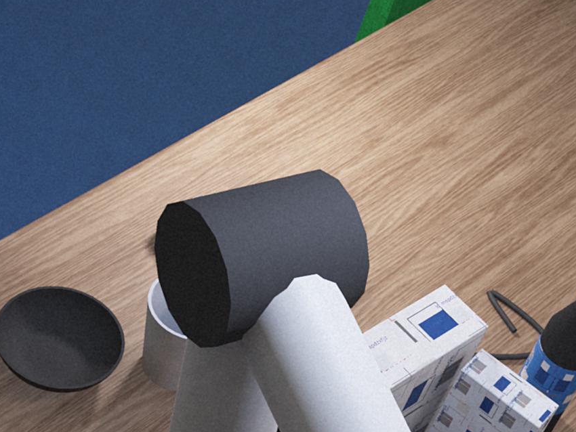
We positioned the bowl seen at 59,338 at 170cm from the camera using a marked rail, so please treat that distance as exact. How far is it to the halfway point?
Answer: It works out to 85cm.
